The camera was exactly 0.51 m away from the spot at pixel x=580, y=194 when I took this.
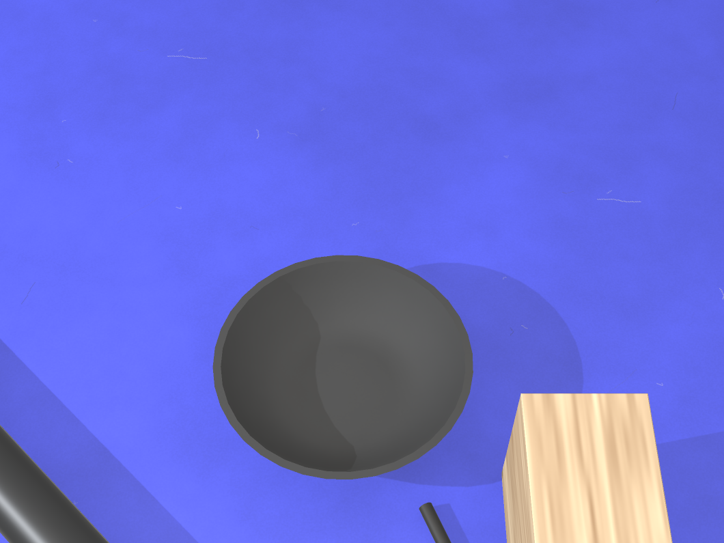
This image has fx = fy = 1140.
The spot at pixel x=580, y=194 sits 0.51 m from the camera.
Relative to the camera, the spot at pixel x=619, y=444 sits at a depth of 0.37 m.
